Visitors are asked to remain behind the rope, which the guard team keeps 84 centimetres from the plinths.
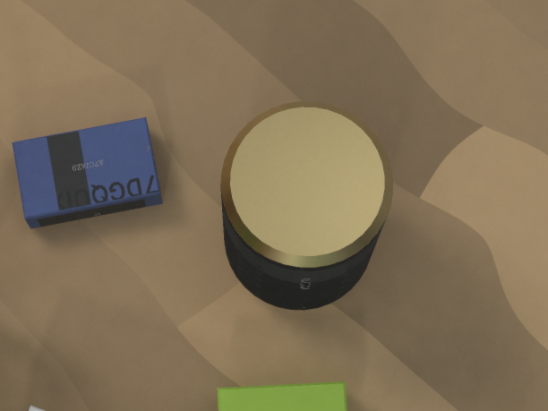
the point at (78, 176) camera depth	70 centimetres
